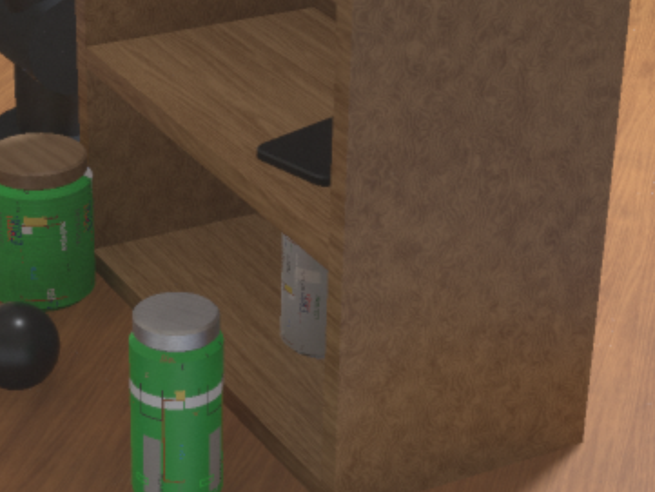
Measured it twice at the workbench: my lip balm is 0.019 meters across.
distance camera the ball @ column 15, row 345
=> 1.4 meters
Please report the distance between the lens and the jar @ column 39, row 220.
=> 1.5 meters
